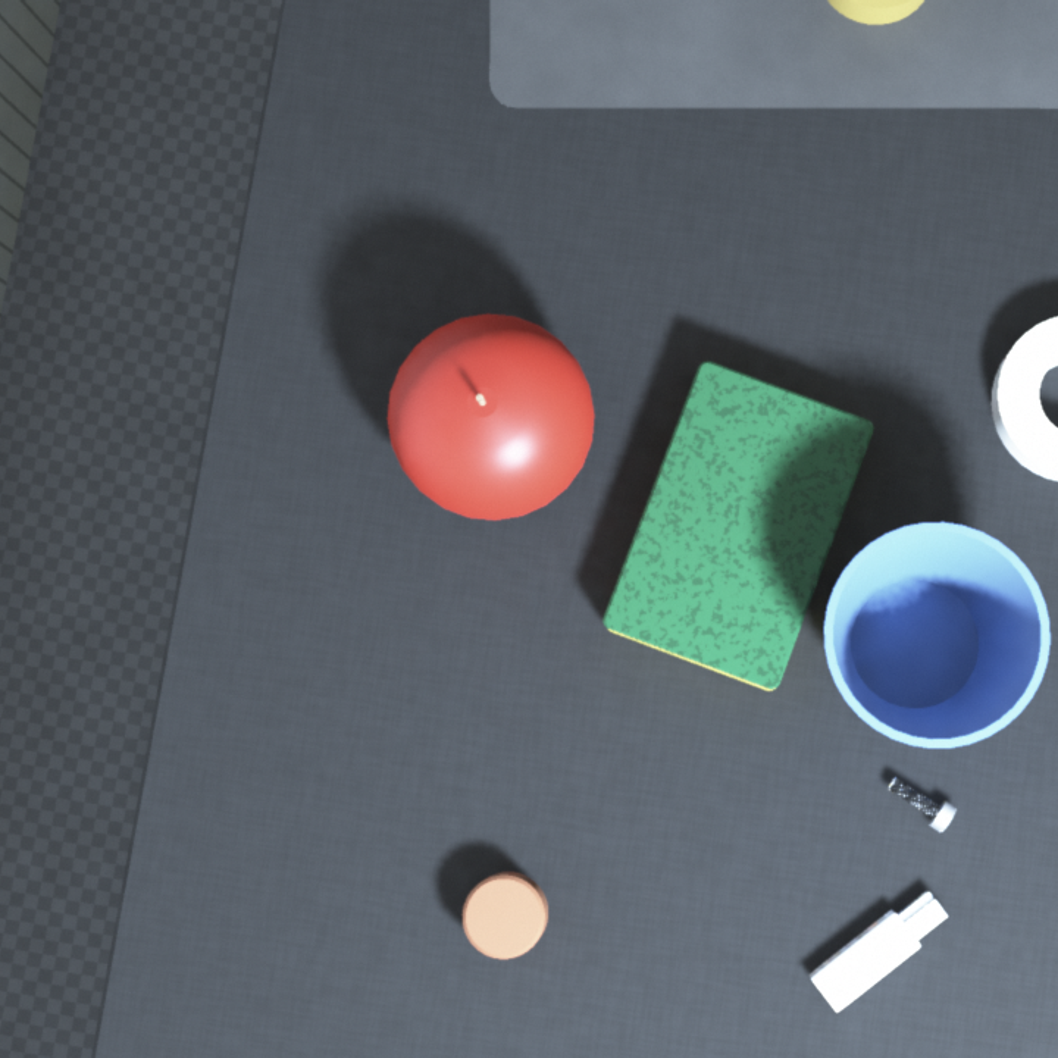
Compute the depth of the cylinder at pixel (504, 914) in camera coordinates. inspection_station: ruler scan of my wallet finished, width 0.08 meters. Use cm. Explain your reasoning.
Actual span ≈ 3.2 cm
Opposite edges: (474, 946), (535, 885)
Span in pixels = √((535 - 474)² + (946 - 885)²) = 86 px
Focal length ≈ 2110 px
Depth = focal length · actual span / span in pixels = 2110 · 3.2 / 86 = 78.5 cm
